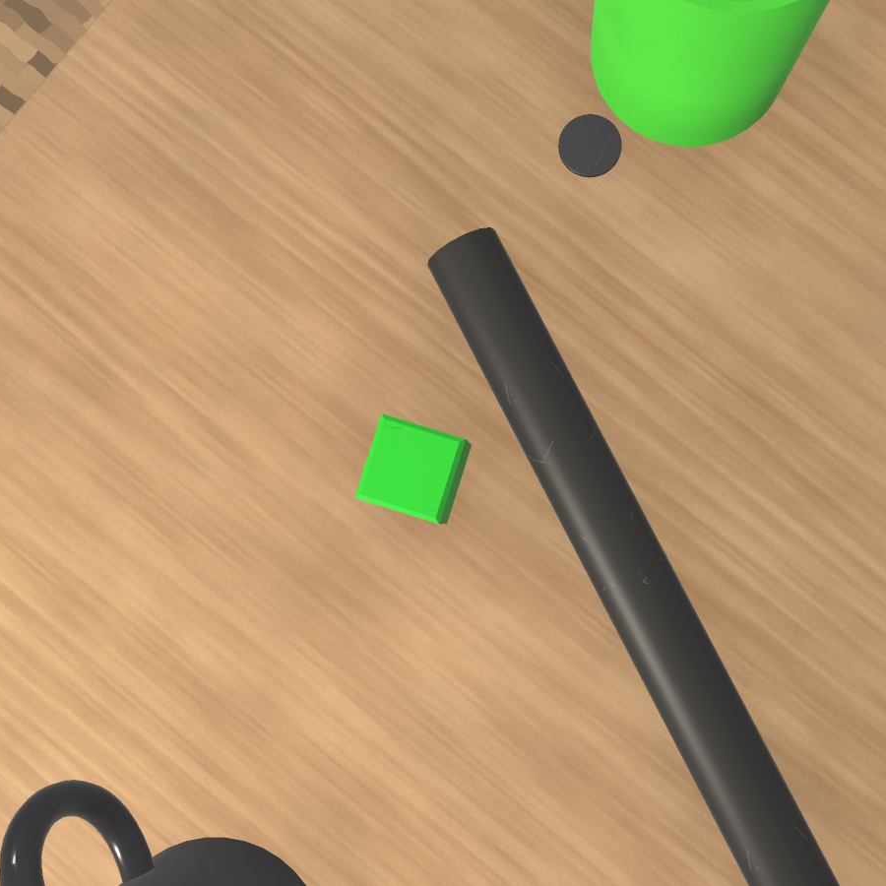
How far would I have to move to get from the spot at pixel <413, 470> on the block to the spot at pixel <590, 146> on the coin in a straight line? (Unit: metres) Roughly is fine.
0.13
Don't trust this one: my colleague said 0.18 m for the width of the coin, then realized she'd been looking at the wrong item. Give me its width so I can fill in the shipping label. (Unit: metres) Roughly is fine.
0.02
